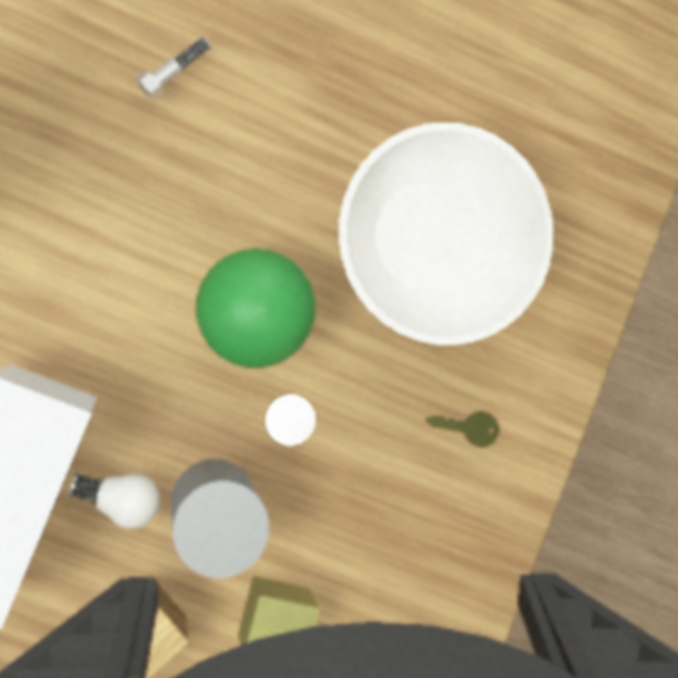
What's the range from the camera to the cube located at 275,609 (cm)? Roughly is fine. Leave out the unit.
44
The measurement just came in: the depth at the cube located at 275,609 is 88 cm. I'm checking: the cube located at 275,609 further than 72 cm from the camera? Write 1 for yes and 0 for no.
1
